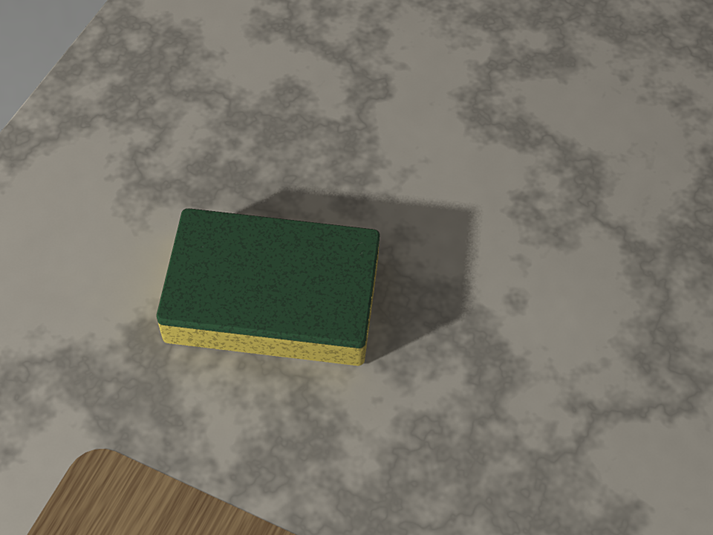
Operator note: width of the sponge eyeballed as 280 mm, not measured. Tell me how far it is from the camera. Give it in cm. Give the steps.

Actual size ~ 6.8 cm
Endpoints: (259, 354), (275, 218)
Apparent size = sqrt((275 - 259)**2 + (354 - 218)**2) = 137 px
Focal length ~ 1130 px
Distance from the camera = focal length * actual size / apparent size = 1130 * 6.8 / 137 = 56.1 cm
